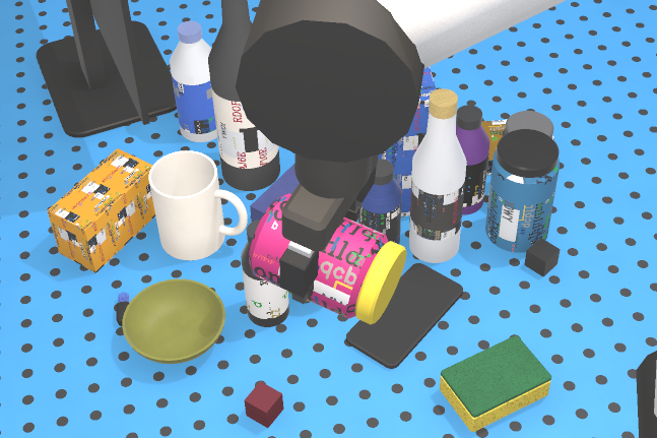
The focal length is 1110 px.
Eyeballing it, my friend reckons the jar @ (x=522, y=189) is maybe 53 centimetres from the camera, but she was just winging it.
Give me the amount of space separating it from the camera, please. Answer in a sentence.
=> The z-distance from the camera to the jar @ (x=522, y=189) is 125.5 centimetres.
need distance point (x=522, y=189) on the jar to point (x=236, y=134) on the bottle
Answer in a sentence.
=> The vector from point (x=522, y=189) on the jar to point (x=236, y=134) on the bottle has a length of 35 centimetres.
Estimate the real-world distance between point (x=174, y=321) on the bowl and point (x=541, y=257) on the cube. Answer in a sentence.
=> The vector from point (x=174, y=321) on the bowl to point (x=541, y=257) on the cube has a length of 42.9 centimetres.
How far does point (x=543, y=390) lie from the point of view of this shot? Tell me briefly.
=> The z-distance from the camera to point (x=543, y=390) is 118.6 centimetres.
